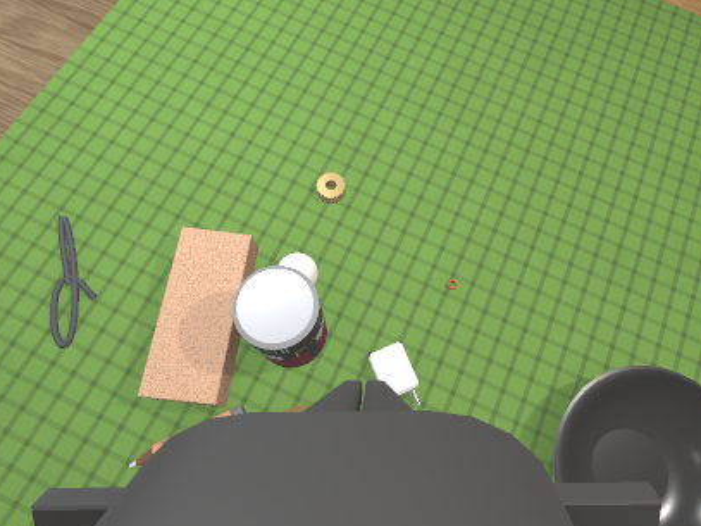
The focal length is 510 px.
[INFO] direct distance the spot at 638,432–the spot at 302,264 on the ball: 36cm
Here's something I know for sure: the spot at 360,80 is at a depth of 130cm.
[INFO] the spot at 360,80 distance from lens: 130cm
